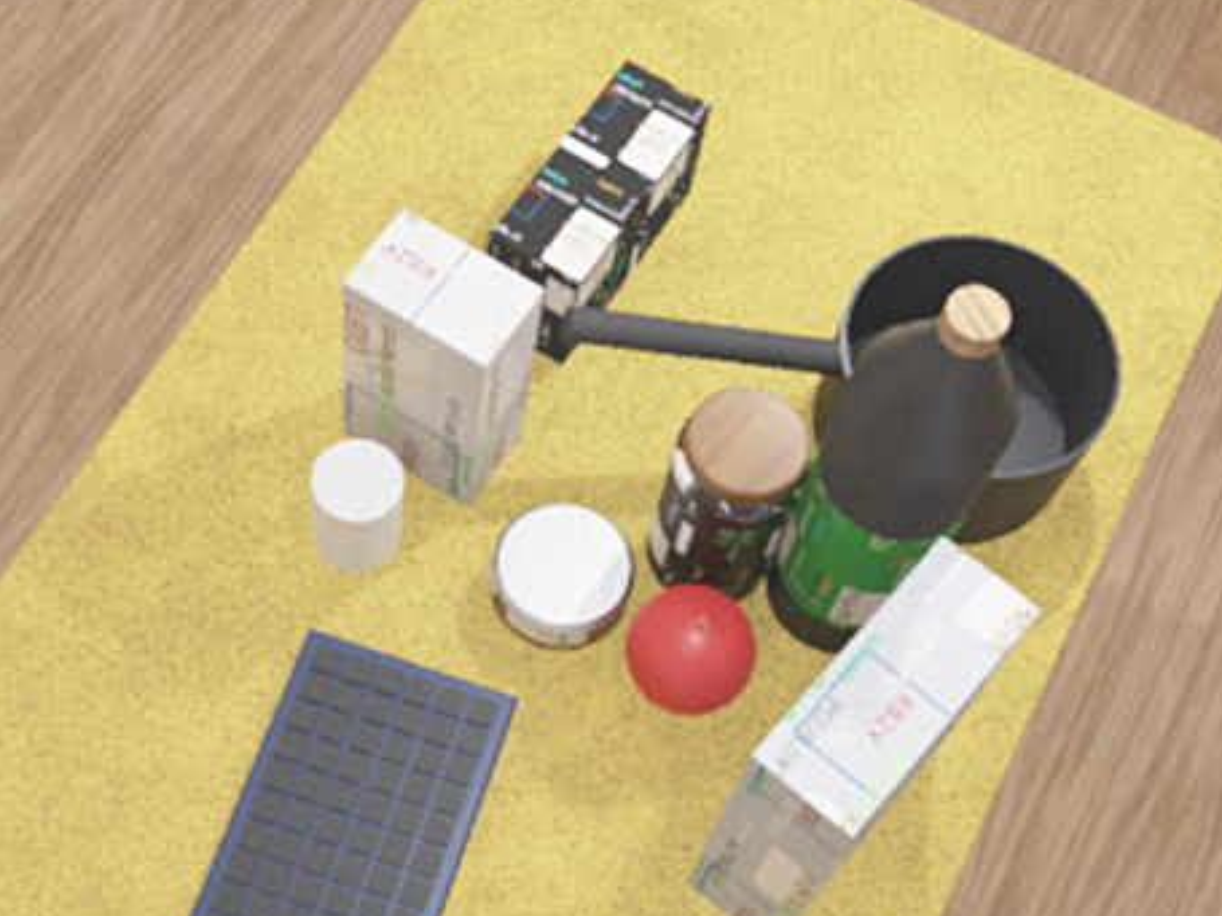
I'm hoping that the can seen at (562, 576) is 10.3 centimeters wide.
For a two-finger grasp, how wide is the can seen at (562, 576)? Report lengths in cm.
8.4
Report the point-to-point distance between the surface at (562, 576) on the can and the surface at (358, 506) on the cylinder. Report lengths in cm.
12.7
